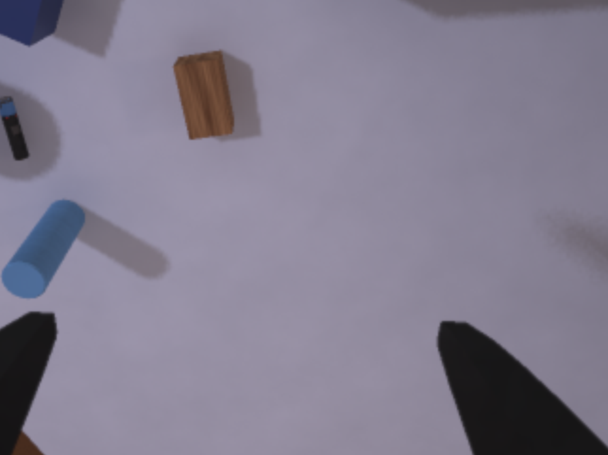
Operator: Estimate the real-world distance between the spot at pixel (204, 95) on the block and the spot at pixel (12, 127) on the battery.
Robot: Around 139 millimeters.
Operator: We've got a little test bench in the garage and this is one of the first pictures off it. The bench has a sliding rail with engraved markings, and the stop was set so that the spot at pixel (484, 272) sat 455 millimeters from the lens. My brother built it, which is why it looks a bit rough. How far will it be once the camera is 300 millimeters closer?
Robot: 155 millimeters.
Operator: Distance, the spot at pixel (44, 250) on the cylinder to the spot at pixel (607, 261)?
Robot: Around 416 millimeters.
